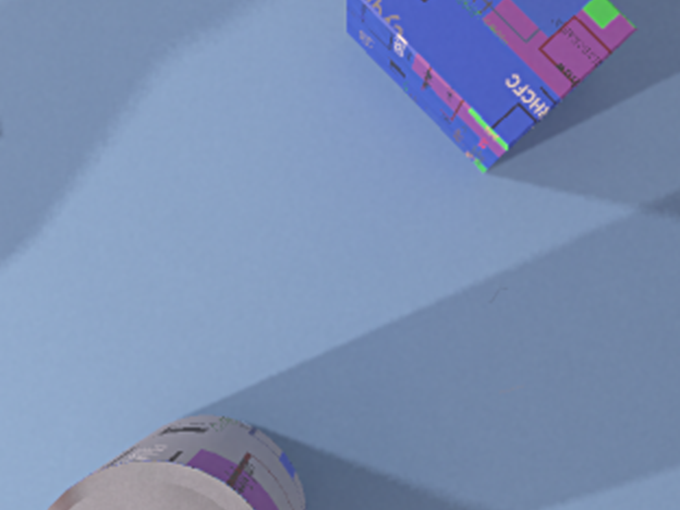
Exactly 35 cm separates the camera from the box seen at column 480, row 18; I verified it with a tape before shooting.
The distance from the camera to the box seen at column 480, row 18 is 35 cm.
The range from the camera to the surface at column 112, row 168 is 41.2 cm.
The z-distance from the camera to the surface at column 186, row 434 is 34.2 cm.
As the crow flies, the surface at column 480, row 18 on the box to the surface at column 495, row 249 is 9.2 cm.
